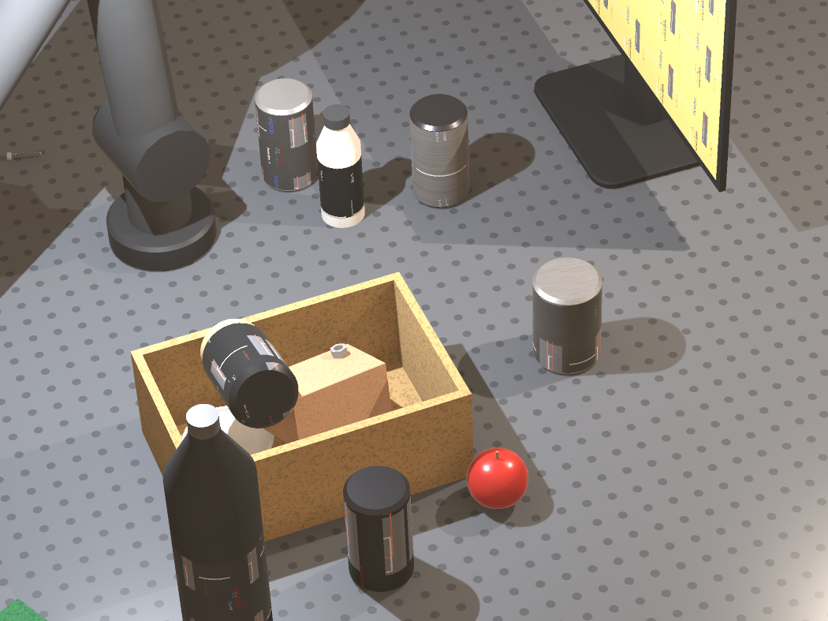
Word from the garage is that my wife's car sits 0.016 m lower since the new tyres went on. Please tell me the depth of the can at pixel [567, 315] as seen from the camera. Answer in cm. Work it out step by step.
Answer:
Real size ~ 12.6 cm
Edge pixels: (567, 257), (567, 373)
Apparent size = 373 - 257 = 116 px
Focal length ~ 2720 px
Depth = focal length * real size / apparent size = 2720 * 12.6 / 116 = 295.4 cm
